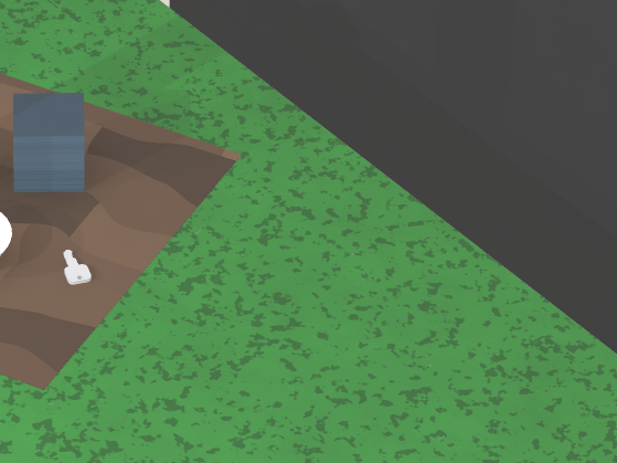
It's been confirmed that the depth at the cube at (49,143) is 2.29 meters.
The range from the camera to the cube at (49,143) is 2.29 meters.
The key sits 2.24 meters from the camera.
